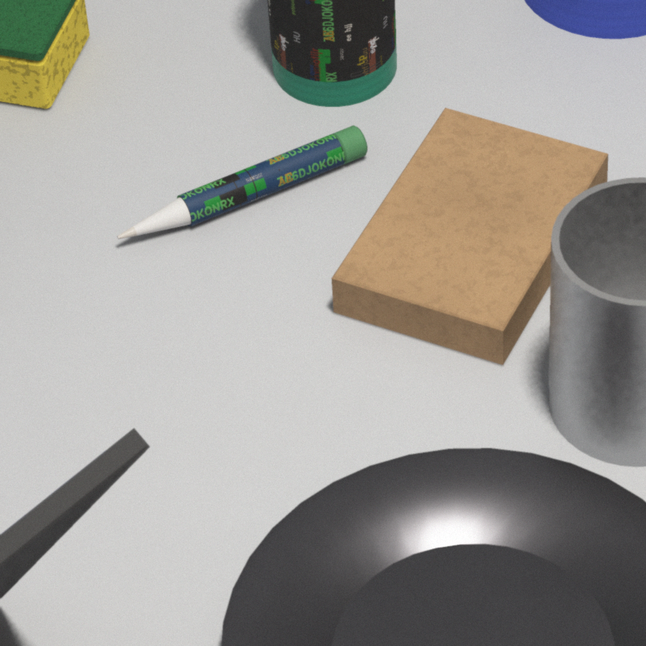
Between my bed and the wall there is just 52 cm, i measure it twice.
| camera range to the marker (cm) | 117.3 |
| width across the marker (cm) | 1.4 |
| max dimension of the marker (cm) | 11.9 |
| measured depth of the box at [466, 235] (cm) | 113.3 |
